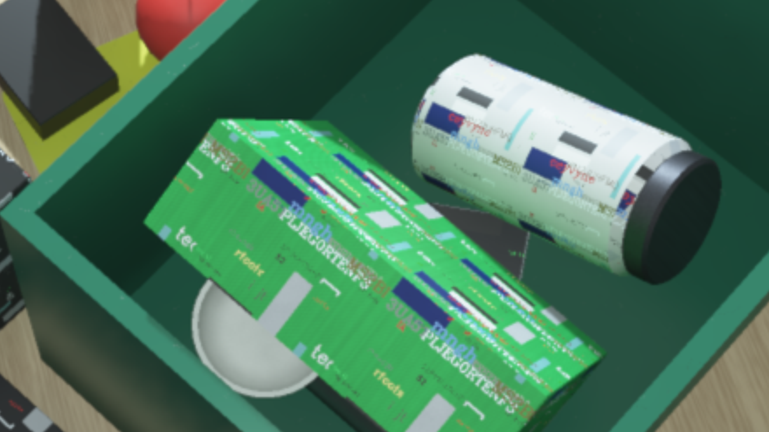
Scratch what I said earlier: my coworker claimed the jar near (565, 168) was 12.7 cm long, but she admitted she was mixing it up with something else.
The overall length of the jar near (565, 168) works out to 16.3 cm.
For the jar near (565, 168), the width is 7.4 cm.
